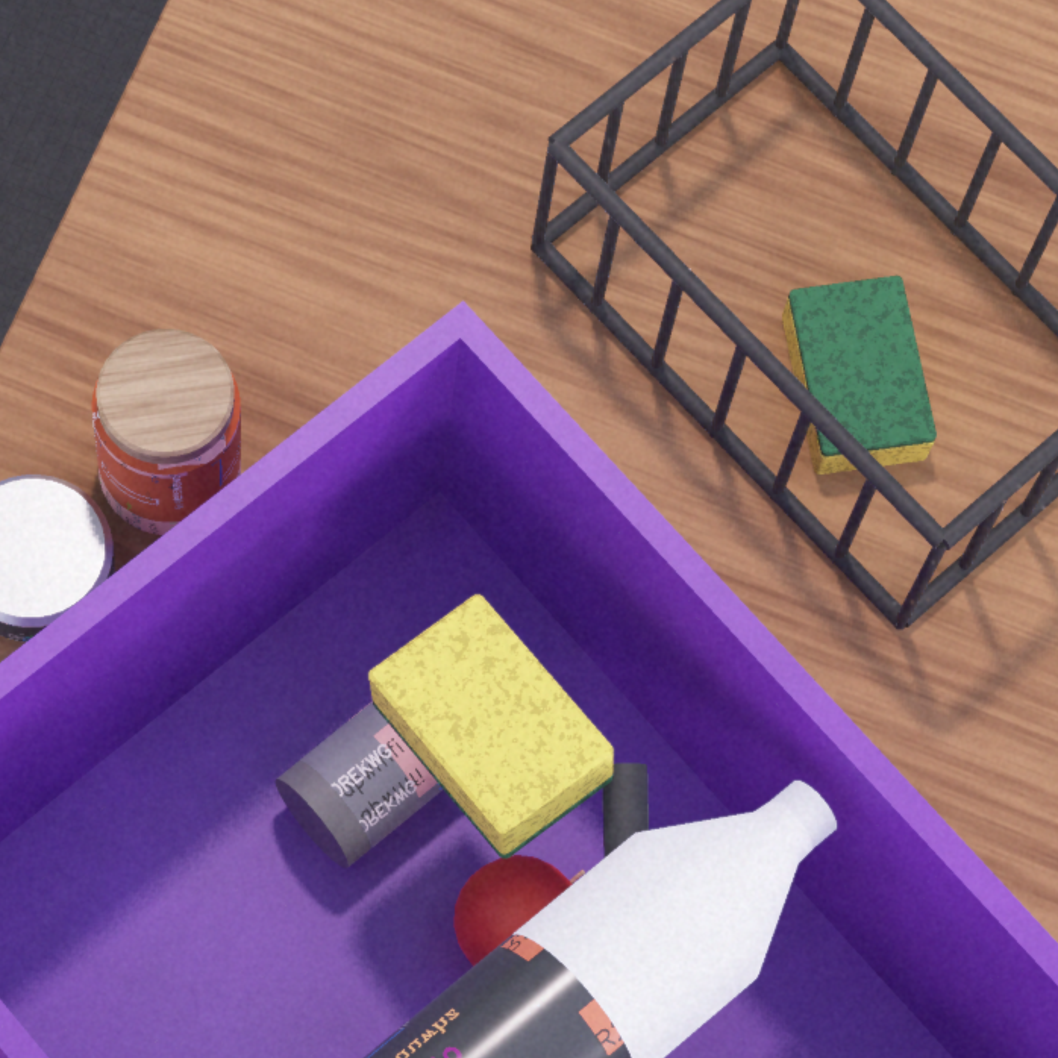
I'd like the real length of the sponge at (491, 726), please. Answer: The span of the sponge at (491, 726) along its longest direction is 0.11 m.
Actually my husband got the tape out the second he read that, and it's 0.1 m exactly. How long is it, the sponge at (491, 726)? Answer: The overall length of the sponge at (491, 726) works out to 0.1 m.
